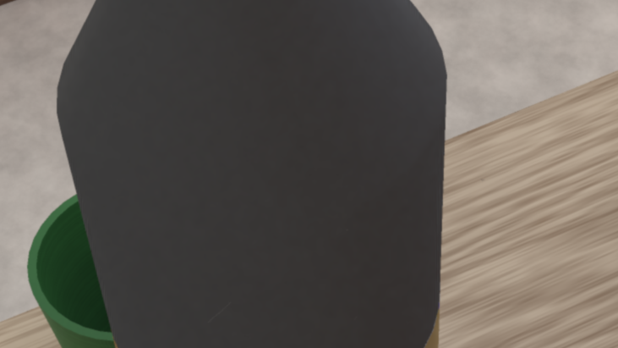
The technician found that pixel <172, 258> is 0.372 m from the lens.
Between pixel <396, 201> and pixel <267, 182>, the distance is 0.037 m.
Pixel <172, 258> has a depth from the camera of 0.372 m.
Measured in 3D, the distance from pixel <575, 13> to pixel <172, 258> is 1.997 m.
